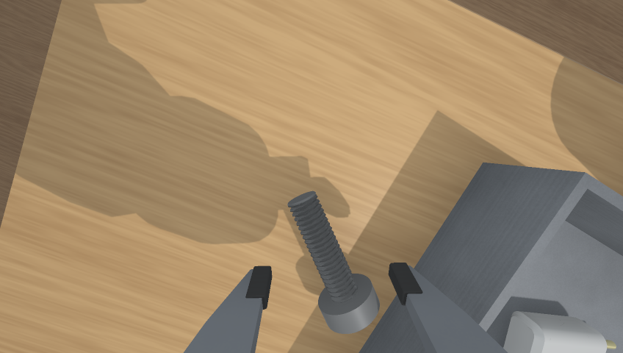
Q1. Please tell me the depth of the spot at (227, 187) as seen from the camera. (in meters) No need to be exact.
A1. 0.14 meters

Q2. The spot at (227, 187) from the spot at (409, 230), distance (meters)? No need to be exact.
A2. 0.11 meters

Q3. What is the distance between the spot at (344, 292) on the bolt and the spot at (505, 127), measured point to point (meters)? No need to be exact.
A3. 0.13 meters

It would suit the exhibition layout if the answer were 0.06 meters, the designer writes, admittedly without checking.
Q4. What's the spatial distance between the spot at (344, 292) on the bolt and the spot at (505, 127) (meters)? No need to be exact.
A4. 0.13 meters

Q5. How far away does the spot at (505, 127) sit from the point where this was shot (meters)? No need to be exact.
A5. 0.14 meters

